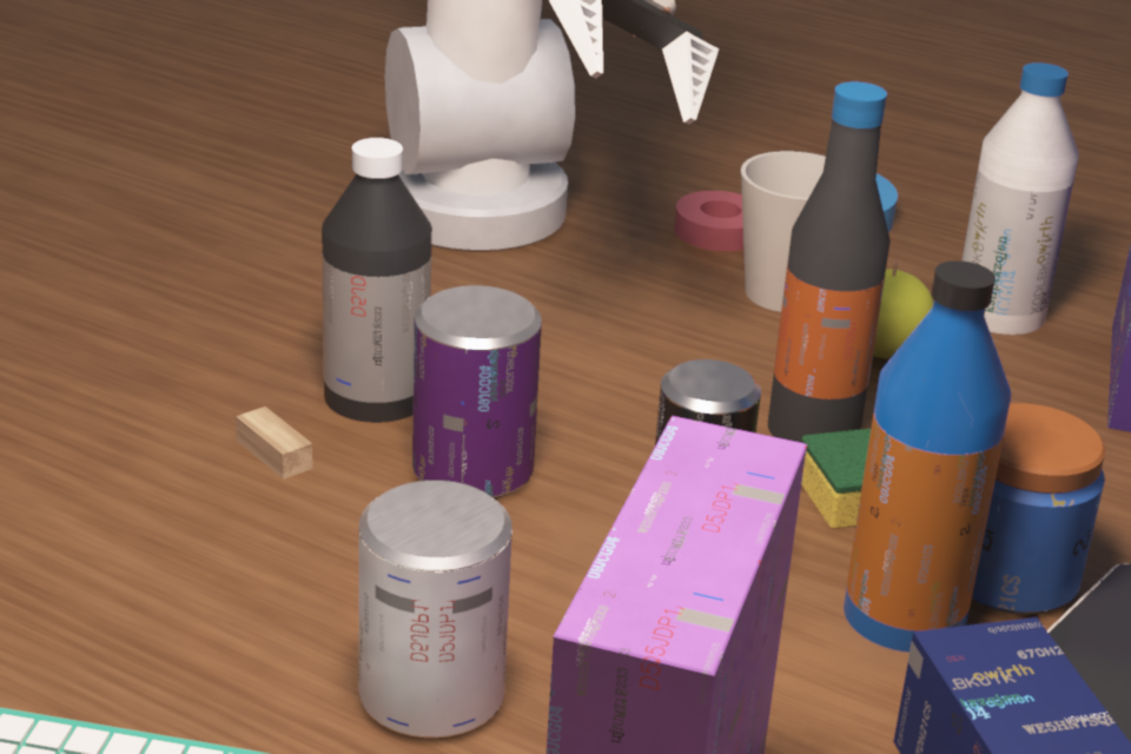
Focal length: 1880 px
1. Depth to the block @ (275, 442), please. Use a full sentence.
Relative to the camera, the block @ (275, 442) sits at a depth of 112.7 centimetres.
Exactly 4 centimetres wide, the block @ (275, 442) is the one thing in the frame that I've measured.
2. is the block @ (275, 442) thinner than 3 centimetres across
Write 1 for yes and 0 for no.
0
